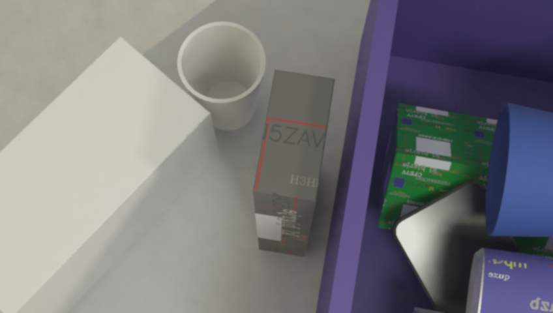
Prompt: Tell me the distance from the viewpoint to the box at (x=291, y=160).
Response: It's about 47.7cm away.

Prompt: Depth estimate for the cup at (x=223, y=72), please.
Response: Somewhere near 67.9cm.

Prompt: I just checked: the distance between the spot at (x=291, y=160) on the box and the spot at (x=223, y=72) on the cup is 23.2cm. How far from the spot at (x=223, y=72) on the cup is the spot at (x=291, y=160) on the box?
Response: 23.2cm

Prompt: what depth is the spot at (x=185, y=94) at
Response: That's 61.3cm.

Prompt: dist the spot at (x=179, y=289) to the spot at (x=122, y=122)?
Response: 15.8cm

